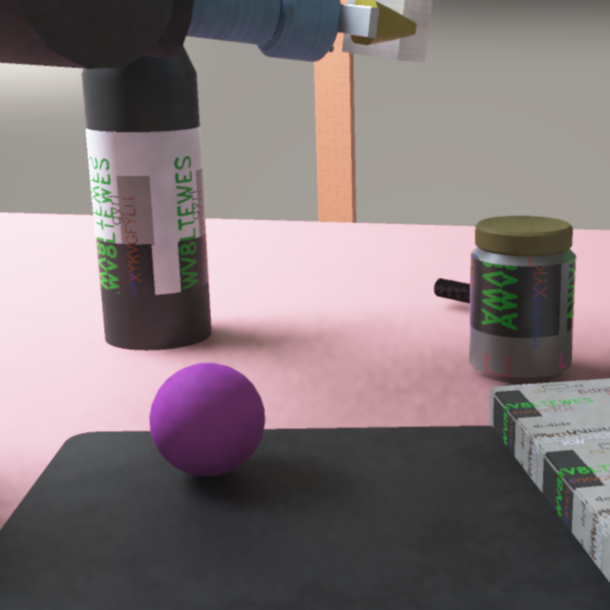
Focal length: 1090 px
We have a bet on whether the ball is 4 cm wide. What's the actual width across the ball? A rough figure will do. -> 5 cm
